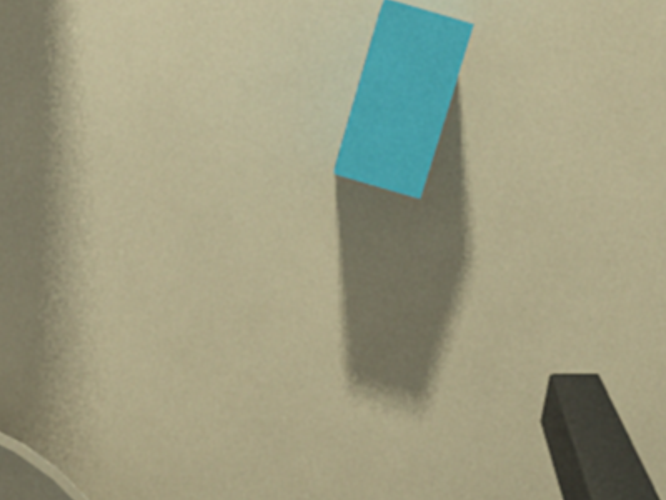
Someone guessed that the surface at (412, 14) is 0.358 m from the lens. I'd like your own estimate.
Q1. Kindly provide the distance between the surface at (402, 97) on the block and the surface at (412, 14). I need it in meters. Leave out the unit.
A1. 0.022

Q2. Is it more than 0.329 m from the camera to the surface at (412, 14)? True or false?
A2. False.

